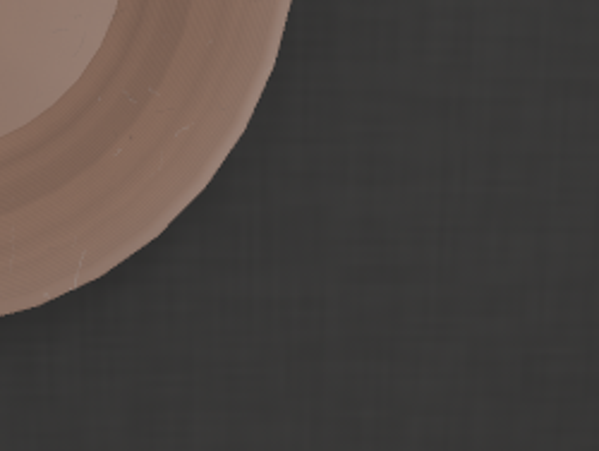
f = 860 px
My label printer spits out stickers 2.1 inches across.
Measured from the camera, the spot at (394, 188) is 8.4 inches away.
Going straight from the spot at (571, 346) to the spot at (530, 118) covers 2.3 inches.
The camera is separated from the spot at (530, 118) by 8.5 inches.
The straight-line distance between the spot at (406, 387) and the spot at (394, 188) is 2 inches.
